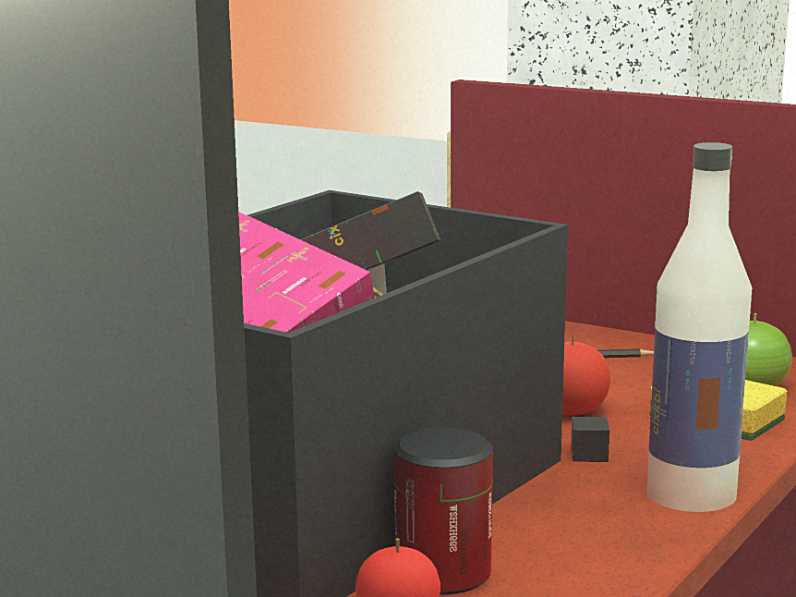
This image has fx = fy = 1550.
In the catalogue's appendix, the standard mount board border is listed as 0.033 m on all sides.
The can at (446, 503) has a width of 0.07 m.
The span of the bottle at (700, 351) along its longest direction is 0.31 m.
